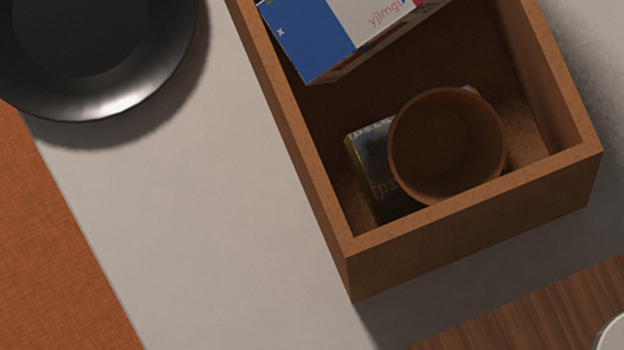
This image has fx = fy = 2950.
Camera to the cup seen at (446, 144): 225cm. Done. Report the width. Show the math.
Distance ≈ 225.0 cm (your figure)
Opposite edges: (389, 164), (500, 118)
Span in the image = sqrt((500 - 389)^2 + (164 - 118)^2) = 120 px
Actual span = distance * span in the image / focal length = 225.0 * 120 / 2950 = 9.2 cm
